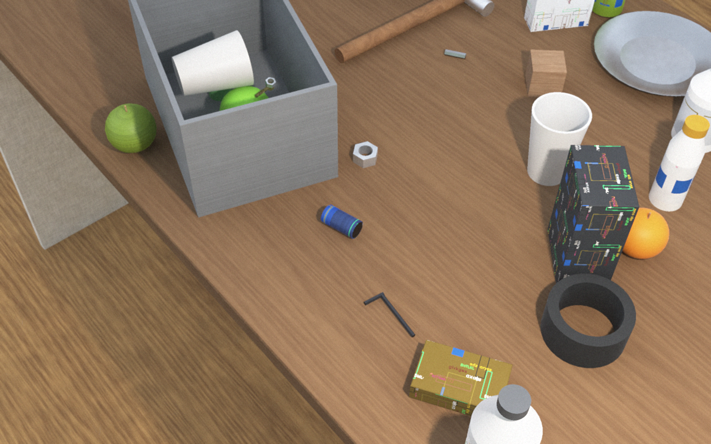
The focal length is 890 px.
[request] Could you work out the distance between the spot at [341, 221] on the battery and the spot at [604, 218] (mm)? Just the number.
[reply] 333
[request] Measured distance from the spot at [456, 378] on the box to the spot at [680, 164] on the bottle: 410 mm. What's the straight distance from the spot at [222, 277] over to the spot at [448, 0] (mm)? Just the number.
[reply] 631
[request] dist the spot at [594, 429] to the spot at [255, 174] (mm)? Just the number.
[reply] 523
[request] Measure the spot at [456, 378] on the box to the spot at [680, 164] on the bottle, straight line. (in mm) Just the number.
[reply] 410
